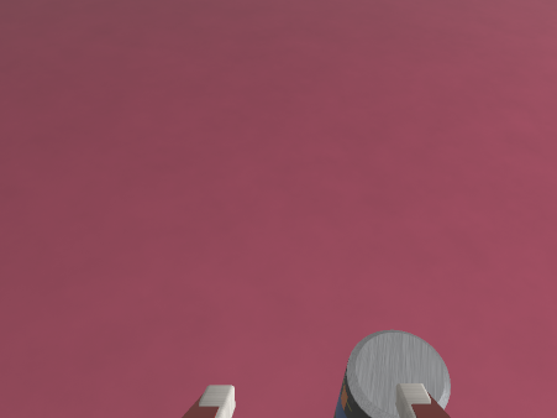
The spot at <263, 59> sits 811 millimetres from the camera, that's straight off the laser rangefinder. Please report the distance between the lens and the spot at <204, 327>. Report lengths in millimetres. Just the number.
432
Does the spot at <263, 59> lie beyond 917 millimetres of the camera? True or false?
false
